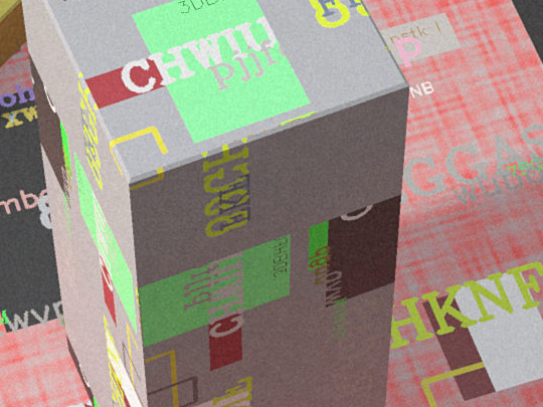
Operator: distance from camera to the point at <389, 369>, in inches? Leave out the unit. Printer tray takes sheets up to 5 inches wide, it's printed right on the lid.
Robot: 29.6
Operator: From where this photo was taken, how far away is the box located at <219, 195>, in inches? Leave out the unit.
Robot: 22.6
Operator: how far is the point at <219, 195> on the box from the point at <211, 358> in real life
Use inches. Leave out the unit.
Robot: 2.8
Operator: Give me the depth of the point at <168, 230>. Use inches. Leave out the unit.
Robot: 22.8
